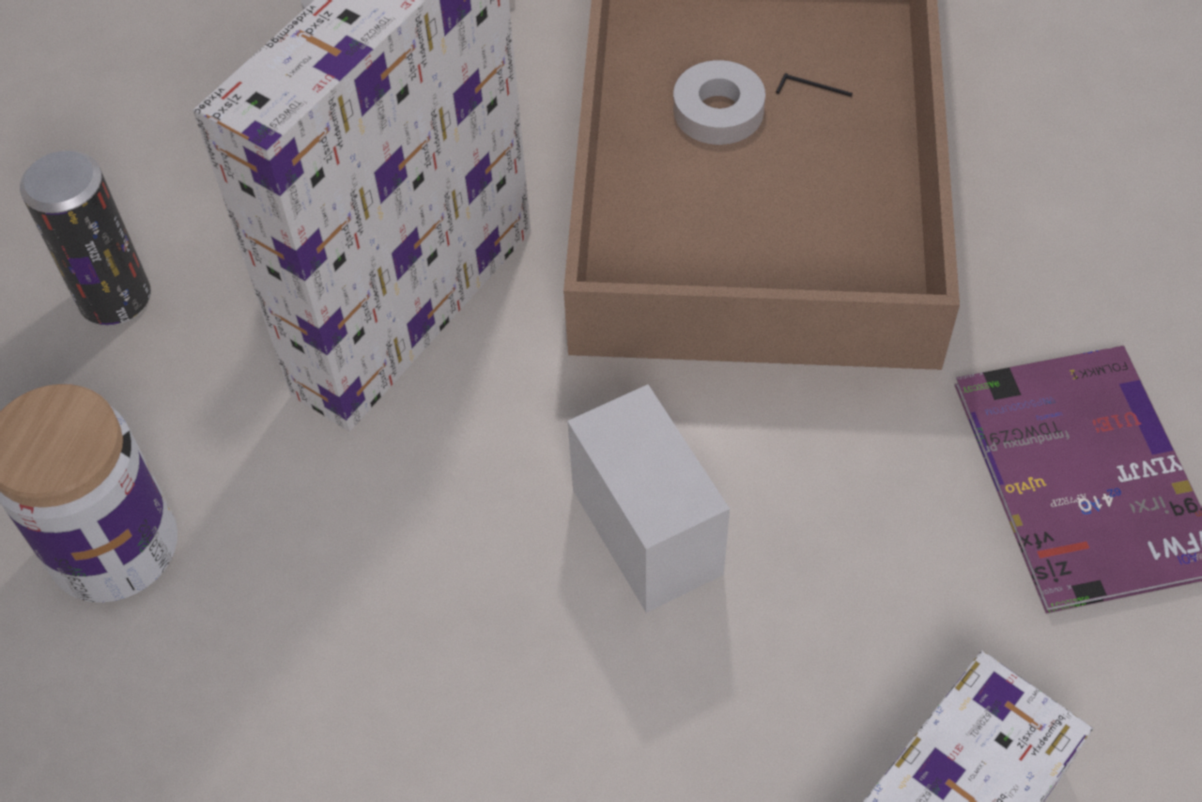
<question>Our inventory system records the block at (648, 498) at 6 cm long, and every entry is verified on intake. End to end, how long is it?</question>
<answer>6 cm.</answer>
